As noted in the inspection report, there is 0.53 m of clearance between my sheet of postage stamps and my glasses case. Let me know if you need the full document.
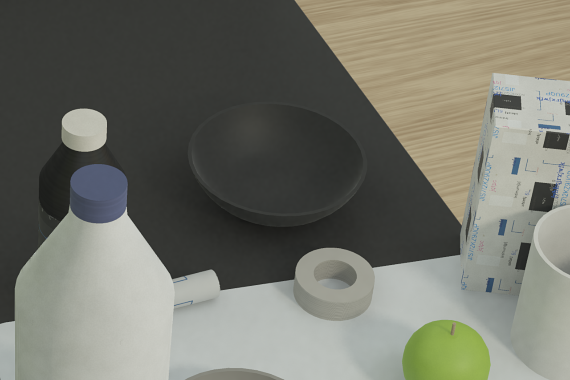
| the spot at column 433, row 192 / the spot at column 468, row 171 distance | 1.05 m. |
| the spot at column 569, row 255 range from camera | 1.39 m. |
